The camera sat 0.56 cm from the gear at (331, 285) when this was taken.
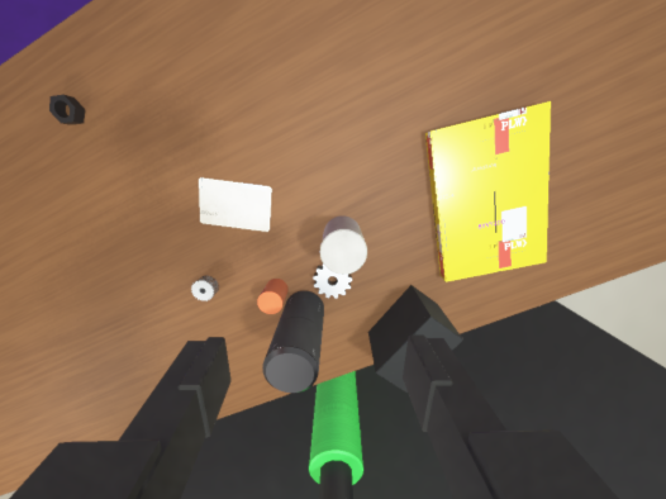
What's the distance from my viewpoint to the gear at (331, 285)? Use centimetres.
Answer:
About 36 cm, going by the photo. Is 0.56 cm a typo?
